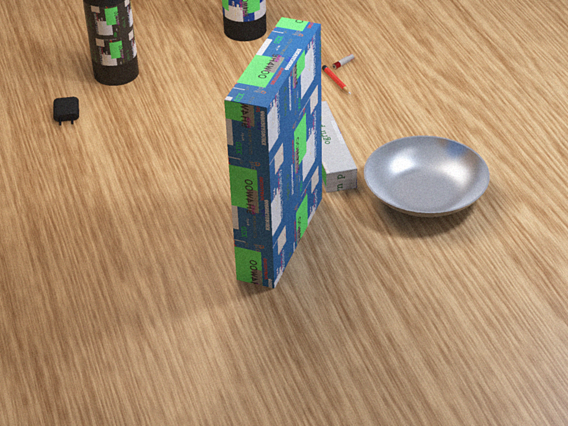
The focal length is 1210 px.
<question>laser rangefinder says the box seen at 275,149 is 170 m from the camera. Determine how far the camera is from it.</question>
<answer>Roughly 1.51 m. The 170 m figure must have the wrong number or unit.</answer>
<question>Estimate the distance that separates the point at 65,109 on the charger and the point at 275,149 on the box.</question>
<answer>The distance is about 0.55 m.</answer>
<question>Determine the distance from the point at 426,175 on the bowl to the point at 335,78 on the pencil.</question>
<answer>About 0.29 m, straight-line.</answer>
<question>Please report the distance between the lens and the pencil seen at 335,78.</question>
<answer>Maybe 2.01 m.</answer>
